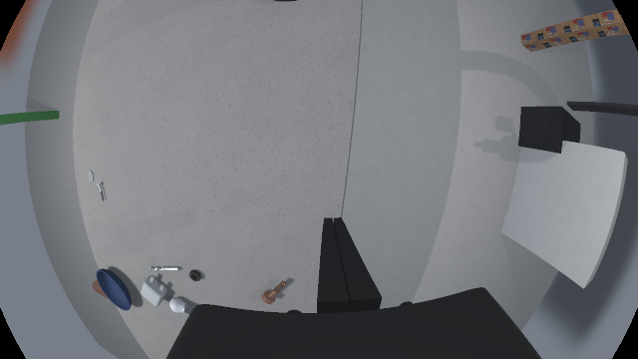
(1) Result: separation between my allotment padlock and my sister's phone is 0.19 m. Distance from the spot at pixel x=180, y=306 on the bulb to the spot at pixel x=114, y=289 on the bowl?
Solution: 0.227 m
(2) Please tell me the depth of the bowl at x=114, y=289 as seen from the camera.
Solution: 0.268 m
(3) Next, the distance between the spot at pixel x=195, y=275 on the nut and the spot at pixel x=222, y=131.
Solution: 0.209 m
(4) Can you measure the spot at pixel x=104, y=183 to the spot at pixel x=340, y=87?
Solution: 0.393 m
